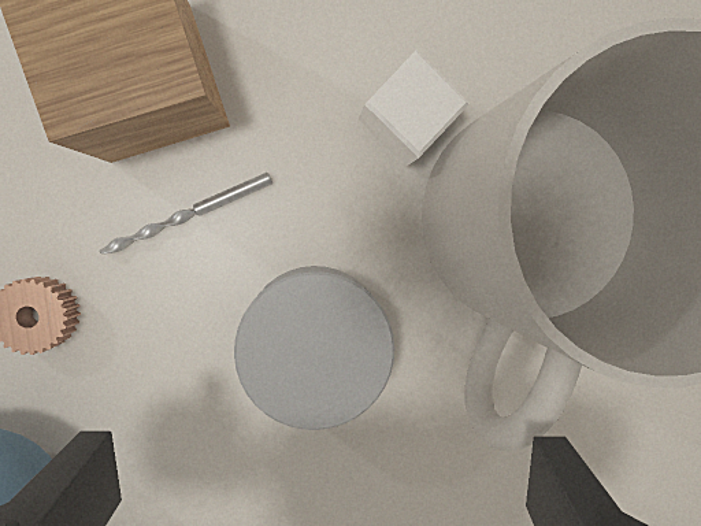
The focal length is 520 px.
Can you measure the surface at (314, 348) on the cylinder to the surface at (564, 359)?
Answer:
8.2 centimeters
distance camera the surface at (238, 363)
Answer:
18 centimeters
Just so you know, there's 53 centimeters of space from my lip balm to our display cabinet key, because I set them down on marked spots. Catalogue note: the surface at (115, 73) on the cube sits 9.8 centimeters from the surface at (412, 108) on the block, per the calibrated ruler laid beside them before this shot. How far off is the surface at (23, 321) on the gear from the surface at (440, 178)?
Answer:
16.8 centimeters
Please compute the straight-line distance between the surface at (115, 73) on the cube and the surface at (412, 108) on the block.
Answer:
9.8 centimeters
